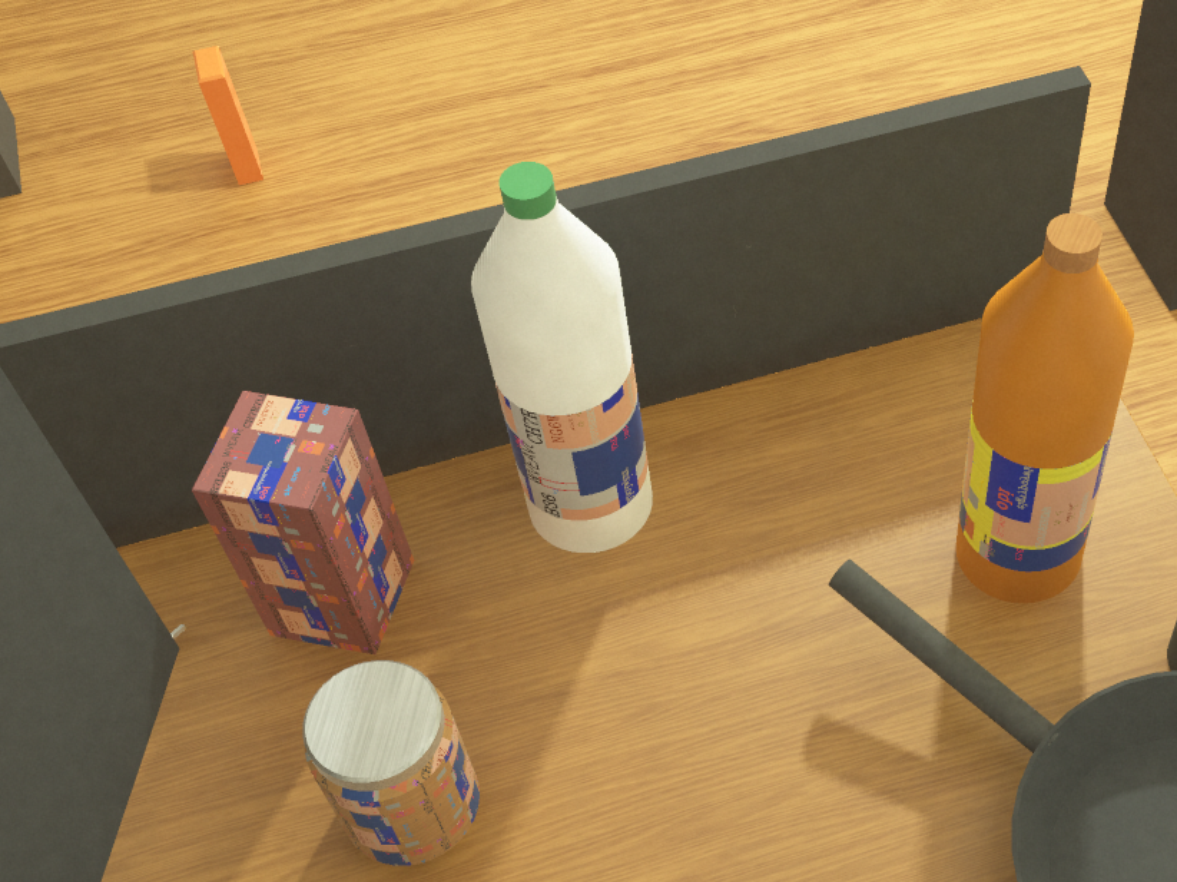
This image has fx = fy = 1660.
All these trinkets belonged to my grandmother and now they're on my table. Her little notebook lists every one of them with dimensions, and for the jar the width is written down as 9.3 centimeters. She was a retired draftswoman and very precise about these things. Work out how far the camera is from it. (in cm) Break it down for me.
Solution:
Real size ~ 9.3 cm (your figure)
Edges: (326, 795), (456, 730)
Size in the image = sqrt((456 - 326)**2 + (795 - 730)**2) = 145 px
Depth = focal length * real size / size in the image = 1660 * 9.3 / 145 = 106.5 cm
